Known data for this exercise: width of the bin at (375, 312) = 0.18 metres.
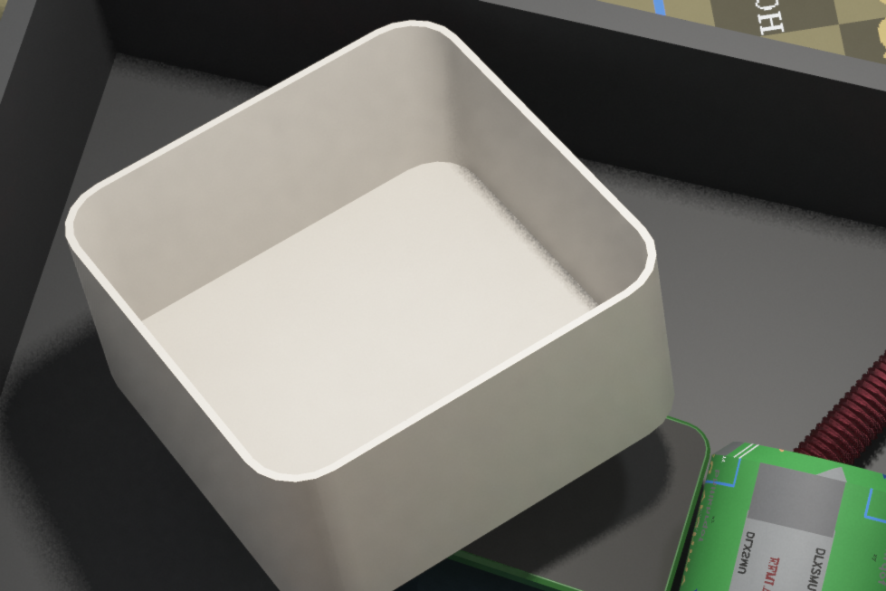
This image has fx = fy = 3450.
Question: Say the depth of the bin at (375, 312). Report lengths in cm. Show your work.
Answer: Actual size ~ 18.0 cm (given)
Opposite edges: (160, 438), (593, 174)
Apparent size = sqrt((593 - 160)**2 + (438 - 174)**2) = 507 px
Distance from the camera = focal length * actual size / apparent size = 3450 * 18.0 / 507 = 122.5 cm
